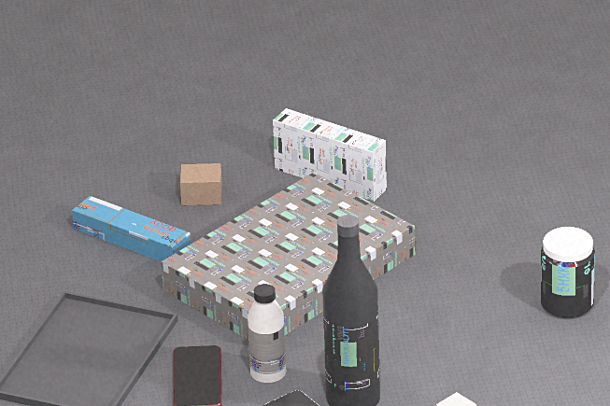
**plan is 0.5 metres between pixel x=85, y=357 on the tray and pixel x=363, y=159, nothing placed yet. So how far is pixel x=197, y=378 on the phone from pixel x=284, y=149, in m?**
0.54 metres

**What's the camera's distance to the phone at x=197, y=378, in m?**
5.08 metres

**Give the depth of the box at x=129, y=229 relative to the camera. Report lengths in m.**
5.35 metres

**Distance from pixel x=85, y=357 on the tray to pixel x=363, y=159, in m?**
0.56 metres

